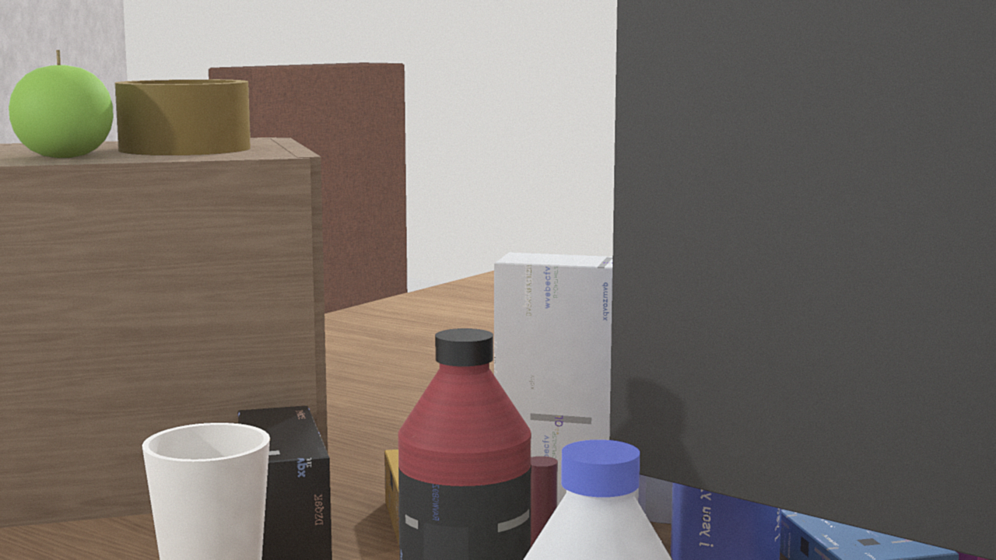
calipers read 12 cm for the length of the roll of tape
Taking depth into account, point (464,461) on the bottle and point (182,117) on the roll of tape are 49.9 cm apart.
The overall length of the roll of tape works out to 12 cm.
